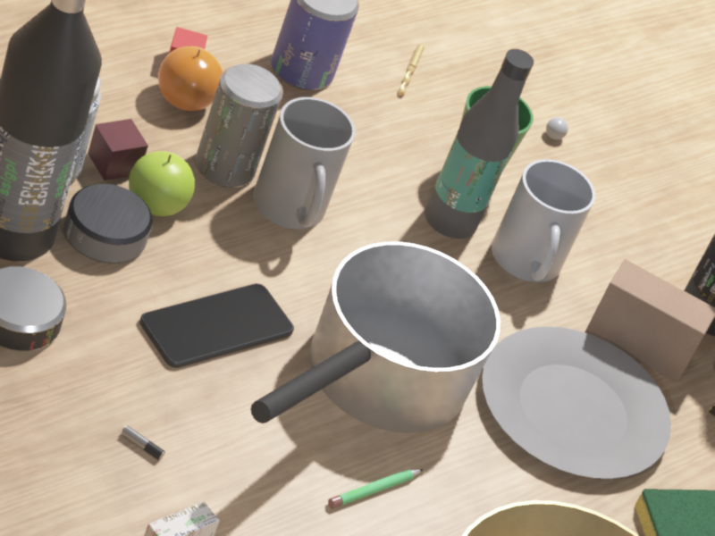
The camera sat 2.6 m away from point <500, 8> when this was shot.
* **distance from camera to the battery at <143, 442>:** 2 m
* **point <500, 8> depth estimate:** 2.6 m
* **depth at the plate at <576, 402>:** 2.2 m
